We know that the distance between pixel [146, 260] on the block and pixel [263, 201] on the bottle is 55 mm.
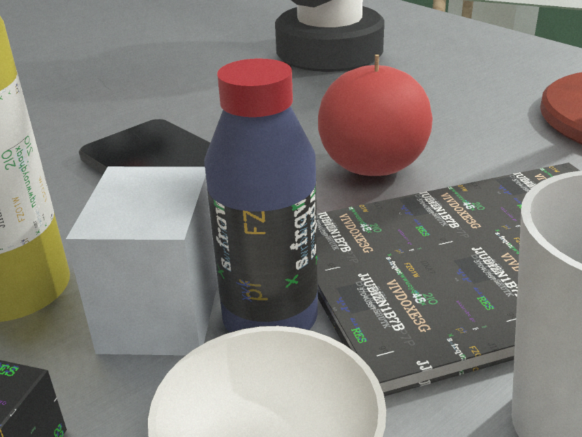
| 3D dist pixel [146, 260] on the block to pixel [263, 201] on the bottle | 55 mm |
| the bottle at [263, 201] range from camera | 270 mm |
